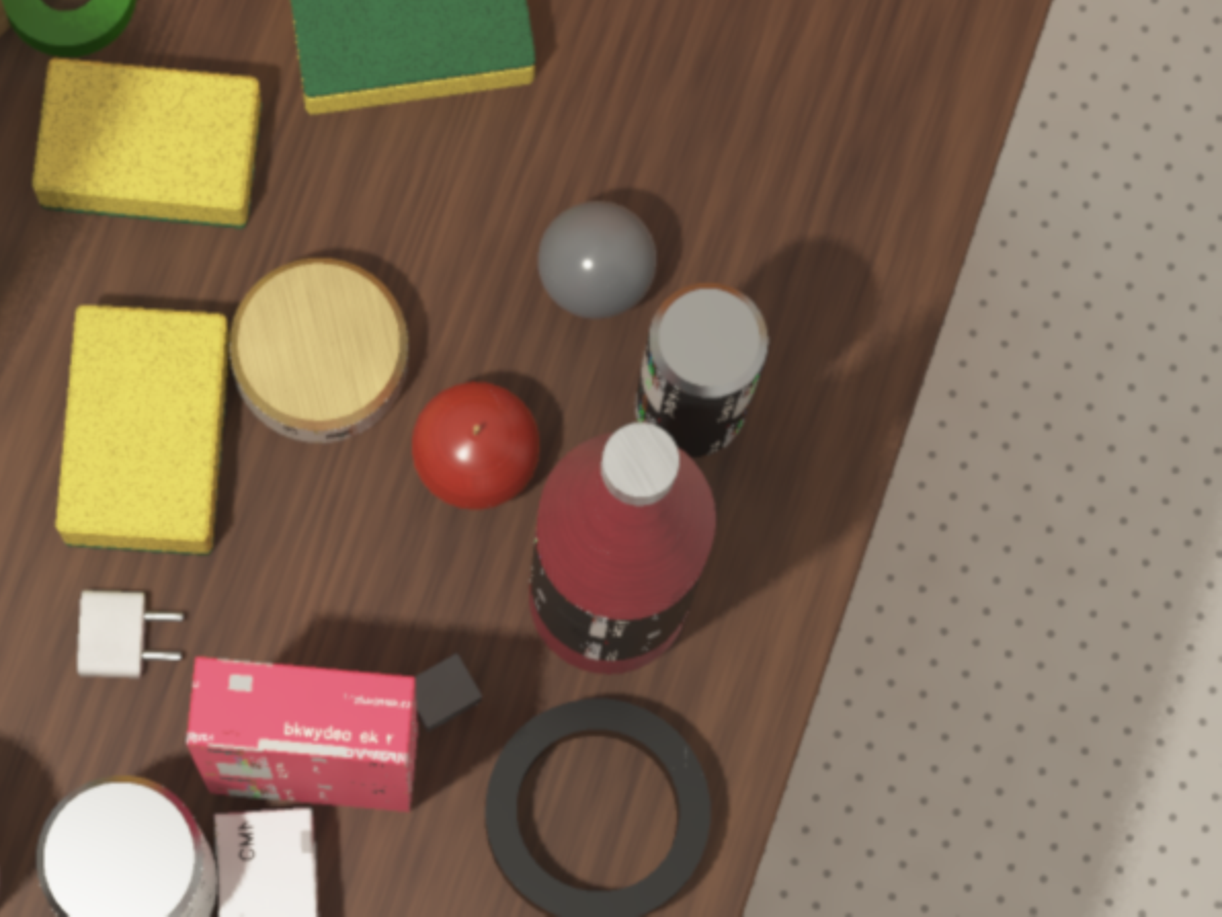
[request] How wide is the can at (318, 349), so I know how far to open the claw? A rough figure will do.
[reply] About 8 cm.
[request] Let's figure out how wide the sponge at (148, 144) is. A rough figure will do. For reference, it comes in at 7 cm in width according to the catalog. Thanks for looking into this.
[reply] 7 cm wide.
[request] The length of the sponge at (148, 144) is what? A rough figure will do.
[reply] It's 10 cm long.
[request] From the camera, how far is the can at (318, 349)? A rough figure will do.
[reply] That's 168 cm.
